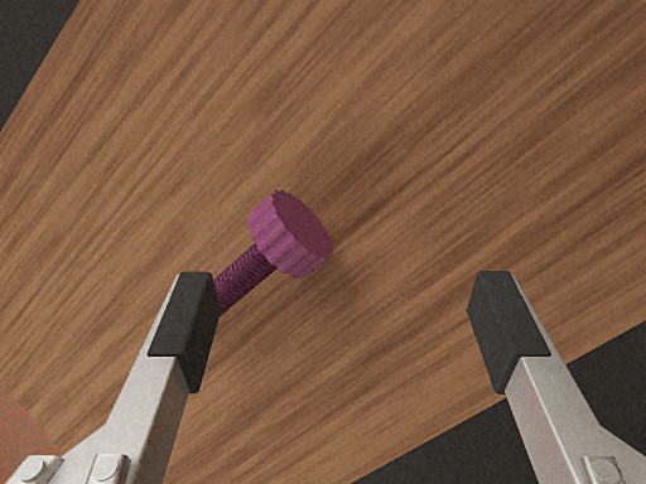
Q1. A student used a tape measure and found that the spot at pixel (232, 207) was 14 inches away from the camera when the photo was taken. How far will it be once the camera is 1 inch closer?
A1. That comes to 13 inches.

